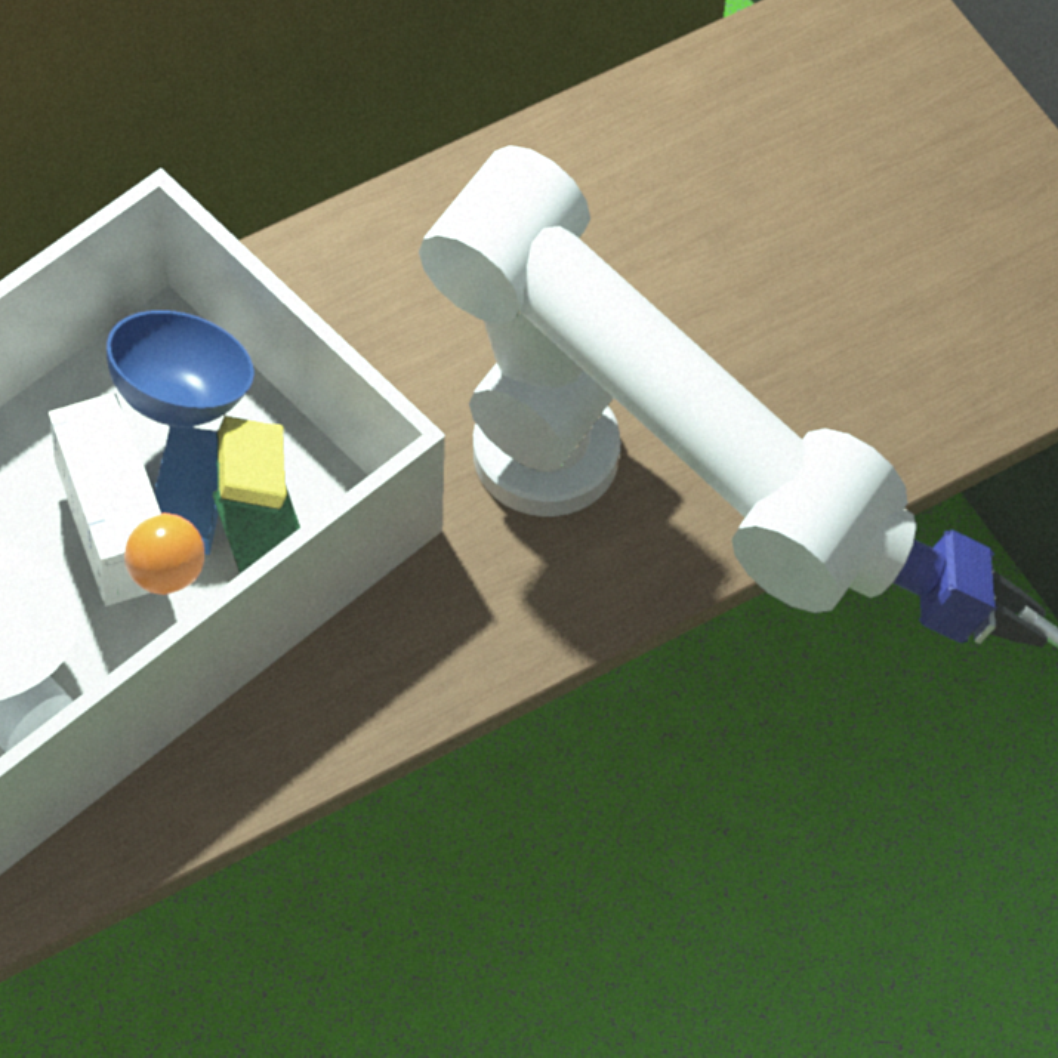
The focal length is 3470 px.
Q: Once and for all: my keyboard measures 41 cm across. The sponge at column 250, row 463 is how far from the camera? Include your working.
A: True size ≈ 6.3 cm
Edge pixels: (218, 463), (284, 463)
Size in the image = 284 - 218 = 66 px
Distance from the camera = focal length × true size / size in the image = 3470 × 6.3 / 66 = 331.2 cm
